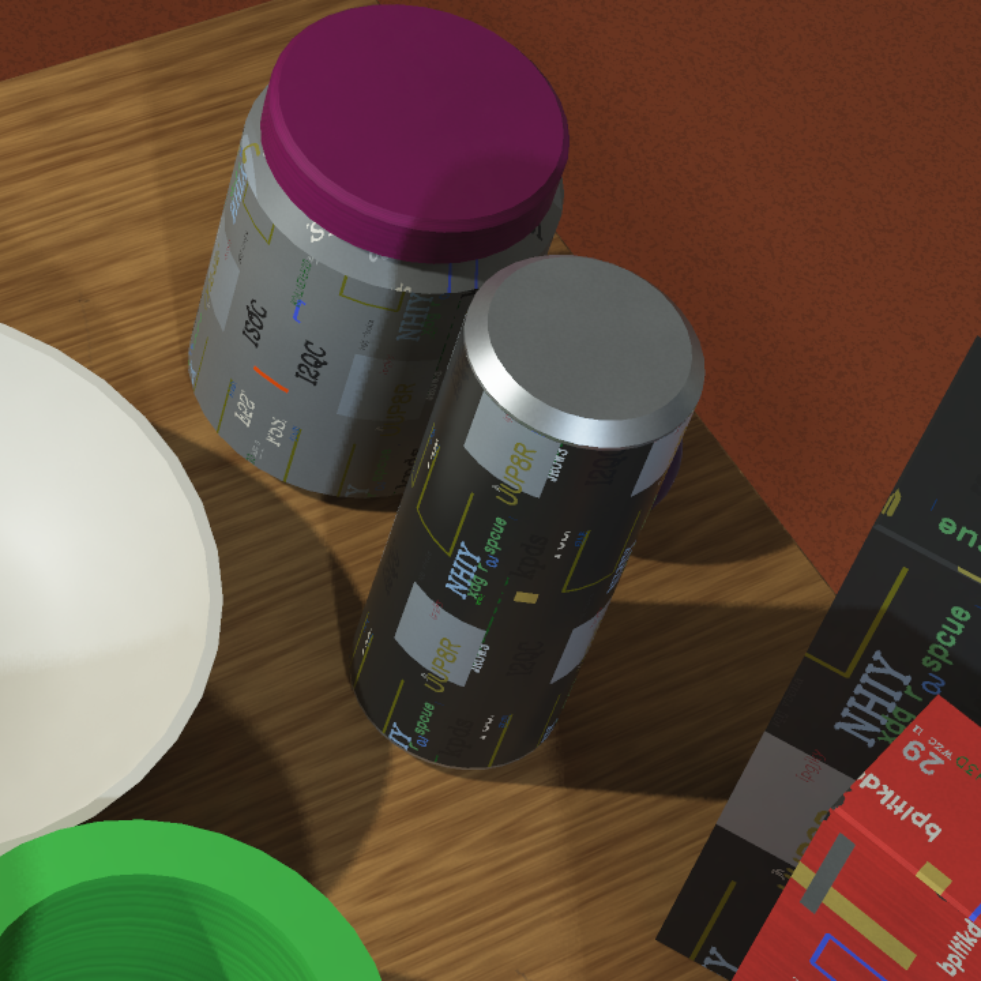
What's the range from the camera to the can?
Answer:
0.748 m
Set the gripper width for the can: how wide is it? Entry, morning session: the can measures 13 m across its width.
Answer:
13 m can't be right. It looks like about 0.051 m.
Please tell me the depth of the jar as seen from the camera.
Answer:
0.797 m
